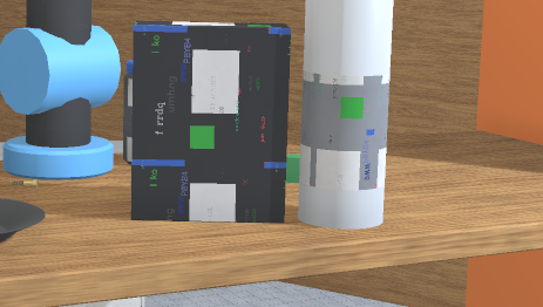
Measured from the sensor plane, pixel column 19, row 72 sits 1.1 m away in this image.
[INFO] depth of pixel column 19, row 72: 1.1 m
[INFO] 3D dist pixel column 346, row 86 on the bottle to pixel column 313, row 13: 0.064 m
